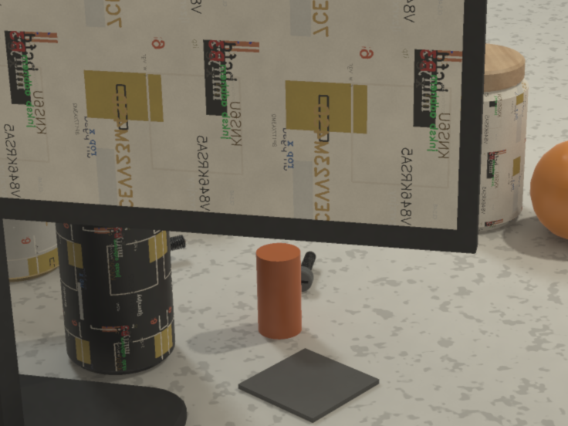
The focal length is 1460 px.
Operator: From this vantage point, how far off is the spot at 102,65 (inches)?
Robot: About 26 in.
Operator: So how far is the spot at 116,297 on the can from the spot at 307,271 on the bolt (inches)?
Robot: About 6.4 in.
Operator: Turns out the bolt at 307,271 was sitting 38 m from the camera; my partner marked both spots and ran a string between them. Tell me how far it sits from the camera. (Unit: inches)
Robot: Roughly 37.6 in. The 38 m figure must have the wrong number or unit.
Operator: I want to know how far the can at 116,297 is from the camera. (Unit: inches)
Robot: About 33 in.
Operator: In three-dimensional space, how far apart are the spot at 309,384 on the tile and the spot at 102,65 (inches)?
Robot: About 10.4 in.
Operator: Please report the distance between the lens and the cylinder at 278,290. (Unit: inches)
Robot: About 34.9 in.
